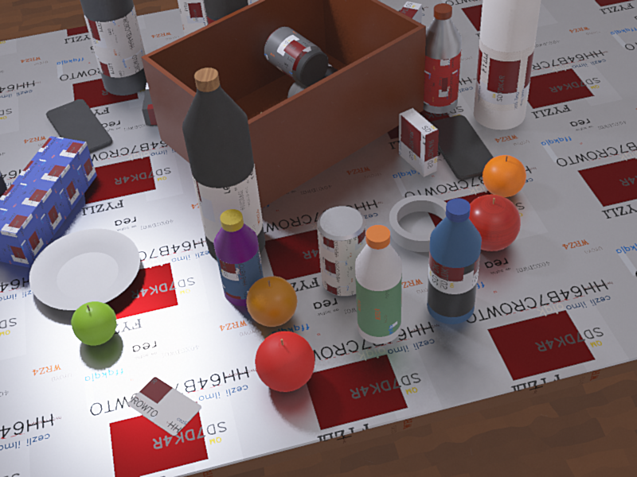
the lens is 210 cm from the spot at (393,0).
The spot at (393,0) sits 210 cm from the camera.
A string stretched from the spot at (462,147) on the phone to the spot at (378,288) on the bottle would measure 50.6 cm.
